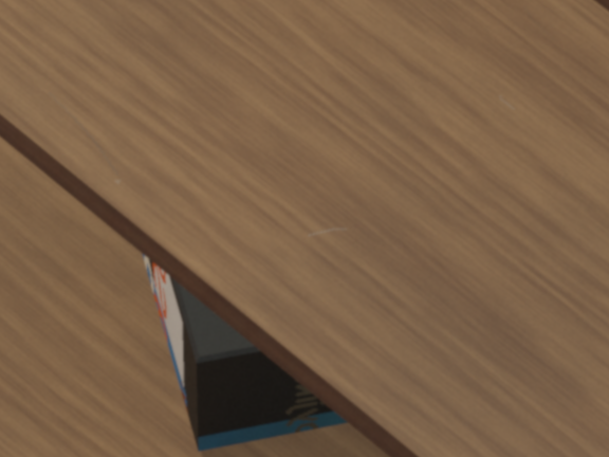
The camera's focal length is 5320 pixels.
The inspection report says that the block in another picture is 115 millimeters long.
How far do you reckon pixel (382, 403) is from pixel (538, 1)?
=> Roughly 90 millimeters in a straight line.
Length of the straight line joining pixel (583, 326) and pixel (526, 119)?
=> approx 45 millimeters
